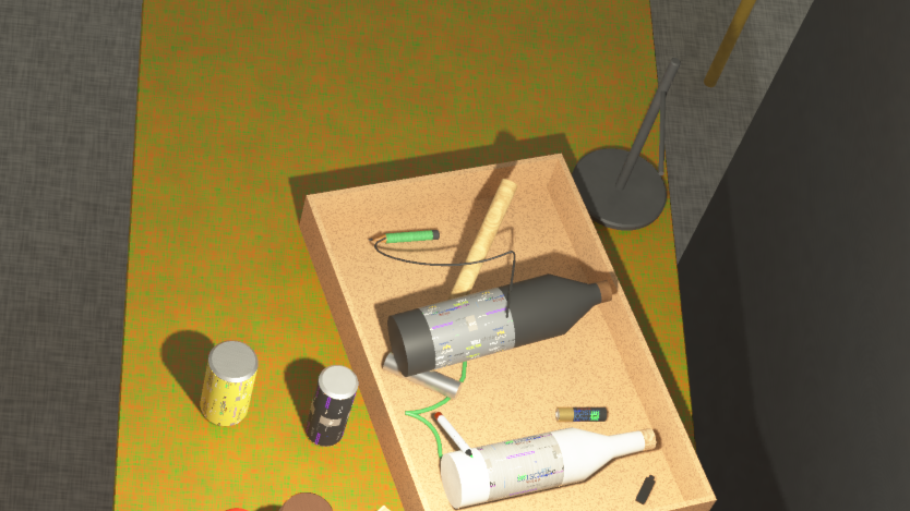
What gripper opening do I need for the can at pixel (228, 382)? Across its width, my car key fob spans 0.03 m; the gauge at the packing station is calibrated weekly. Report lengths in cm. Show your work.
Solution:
Depth: about 271.6 cm
Edges: (205, 378), (252, 388)
Span in the image = sqrt((252 - 205)^2 + (388 - 378)^2) = 48 px
Focal length: about 2050 px
Real span = depth * span in the image / focal length = 271.6 * 48 / 2050 = 6.4 cm
